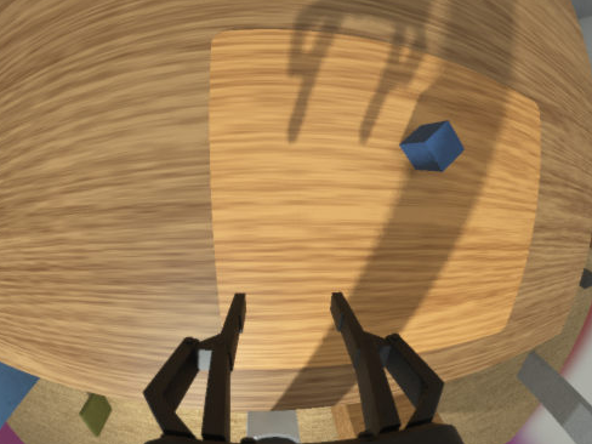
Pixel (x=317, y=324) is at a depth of 11.1 inches.
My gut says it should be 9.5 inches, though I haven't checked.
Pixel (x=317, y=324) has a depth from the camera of 11.1 inches.
